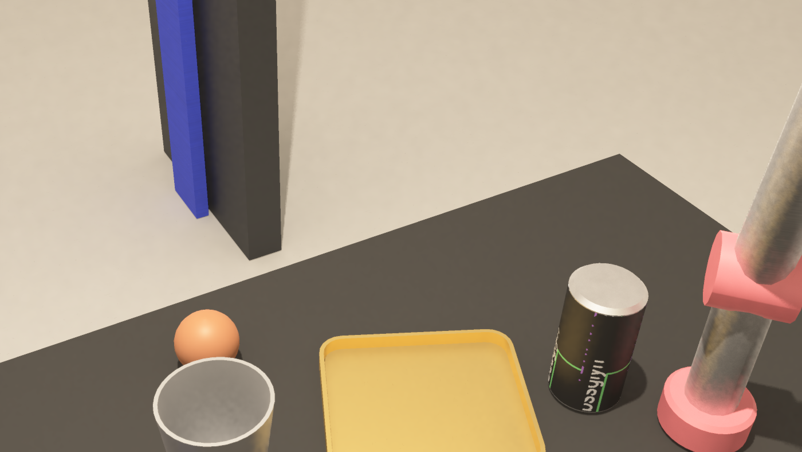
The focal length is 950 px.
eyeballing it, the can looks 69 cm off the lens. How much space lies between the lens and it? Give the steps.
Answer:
Actual size ≈ 13.3 cm
Edge pixels: (575, 409), (615, 265)
Apparent size = √((615 − 575)² + (409 − 265)²) = 149 px
Distance from the camera = focal length × actual size / apparent size = 950 × 13.3 / 149 = 84.8 cm
